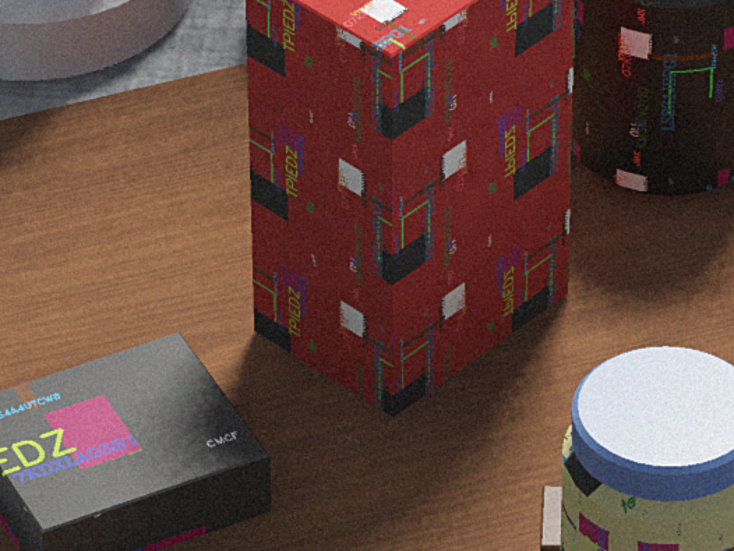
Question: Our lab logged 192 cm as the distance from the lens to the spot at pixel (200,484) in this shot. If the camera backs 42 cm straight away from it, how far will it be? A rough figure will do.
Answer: 234 cm.

